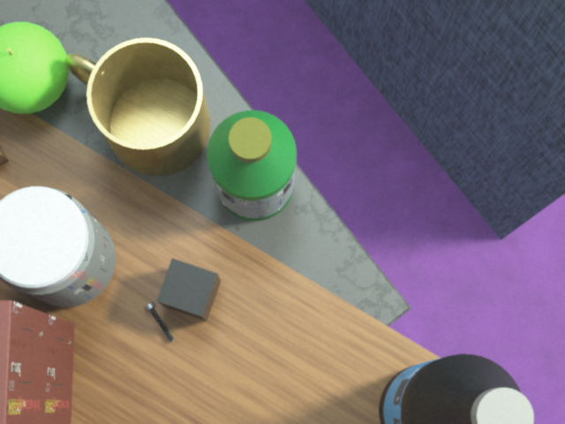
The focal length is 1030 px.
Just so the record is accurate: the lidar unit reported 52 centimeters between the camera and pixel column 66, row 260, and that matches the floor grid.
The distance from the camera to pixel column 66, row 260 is 52 centimeters.
